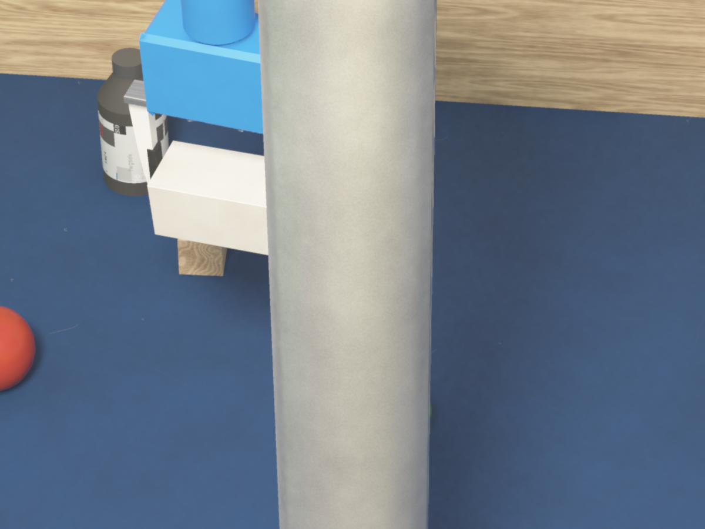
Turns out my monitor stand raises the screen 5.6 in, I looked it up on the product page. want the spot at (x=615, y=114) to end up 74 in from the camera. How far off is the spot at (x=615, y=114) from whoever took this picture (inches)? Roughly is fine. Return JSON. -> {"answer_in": 66}
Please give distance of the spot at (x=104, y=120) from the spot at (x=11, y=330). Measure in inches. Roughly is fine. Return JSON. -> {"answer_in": 10}
